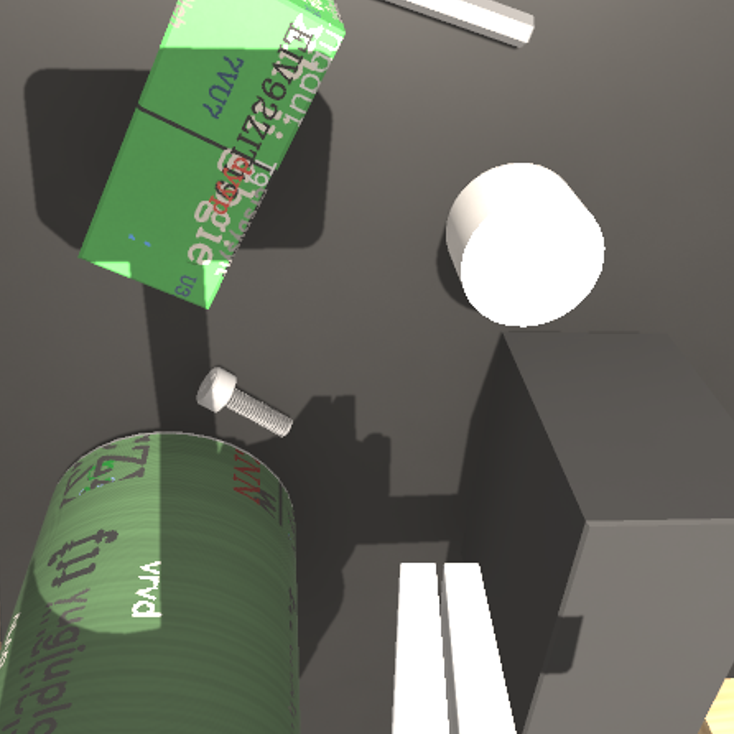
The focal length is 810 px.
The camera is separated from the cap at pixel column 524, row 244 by 0.188m.
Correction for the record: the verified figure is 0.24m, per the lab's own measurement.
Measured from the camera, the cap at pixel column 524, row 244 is 0.24m away.
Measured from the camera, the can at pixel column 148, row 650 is 0.217m away.
